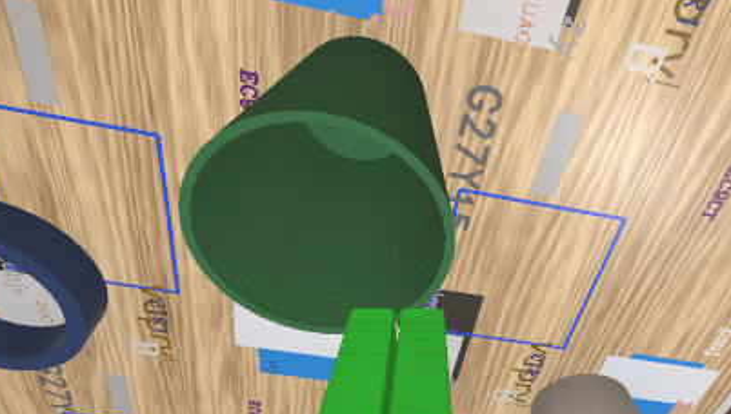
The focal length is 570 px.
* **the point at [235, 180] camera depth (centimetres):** 19.7
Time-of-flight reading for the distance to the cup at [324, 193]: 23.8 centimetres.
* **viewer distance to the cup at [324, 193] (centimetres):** 23.8
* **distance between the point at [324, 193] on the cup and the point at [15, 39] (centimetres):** 13.1
